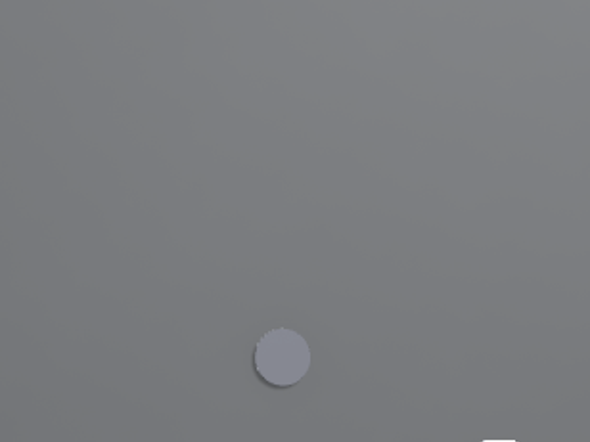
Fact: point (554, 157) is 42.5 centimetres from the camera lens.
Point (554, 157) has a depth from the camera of 42.5 centimetres.
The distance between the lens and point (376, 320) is 40.2 centimetres.
